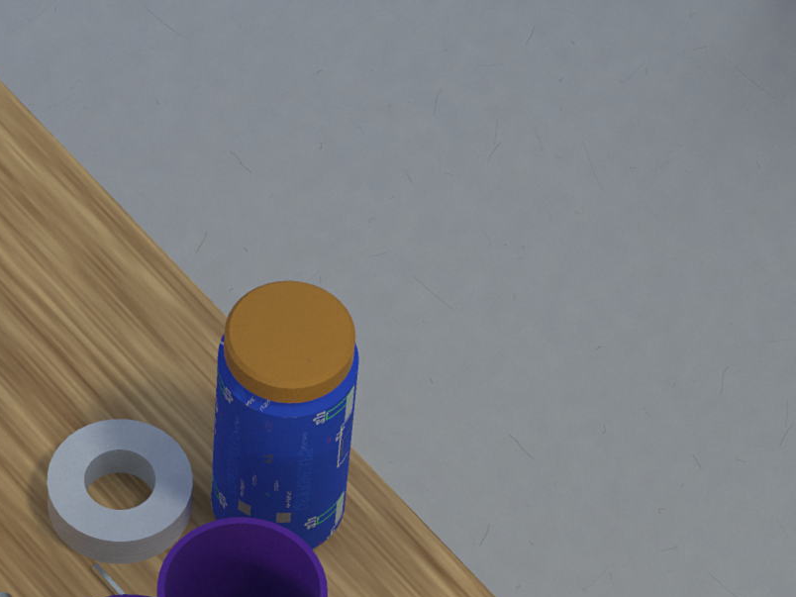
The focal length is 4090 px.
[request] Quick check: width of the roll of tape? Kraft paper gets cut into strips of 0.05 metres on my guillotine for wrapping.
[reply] ~0.06 metres
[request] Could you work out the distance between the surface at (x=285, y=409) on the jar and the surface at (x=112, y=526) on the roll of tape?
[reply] ~0.12 metres
